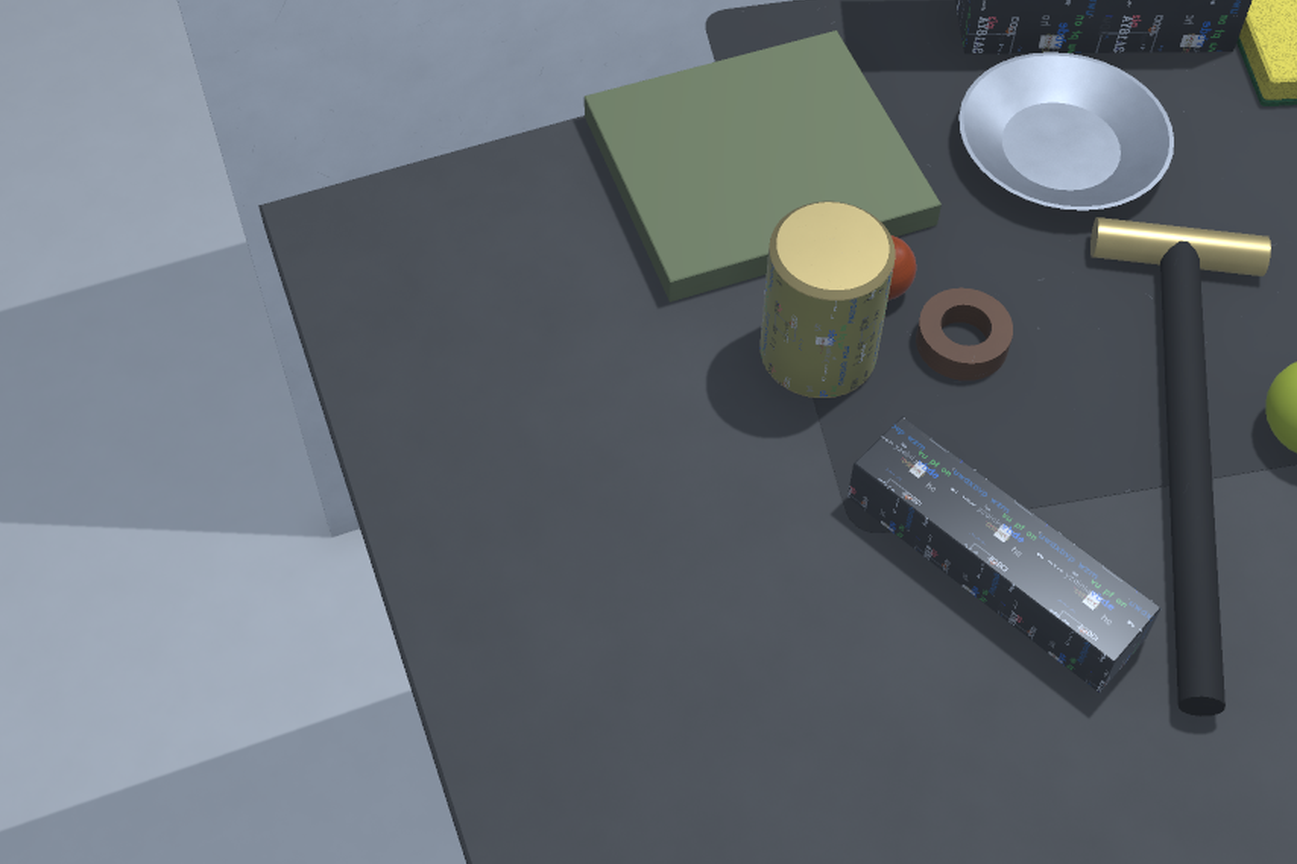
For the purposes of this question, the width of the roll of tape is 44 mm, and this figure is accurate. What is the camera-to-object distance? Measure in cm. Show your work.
Actual size ≈ 4.4 cm (as stated)
Opposite edges: (919, 324), (1009, 343)
Size in the image = √((1009 - 919)² + (343 - 324)²) = 92 px
Focal length ≈ 1750 px
Distance = focal length · actual size / size in the image = 1750 · 4.4 / 92 = 83.7 cm
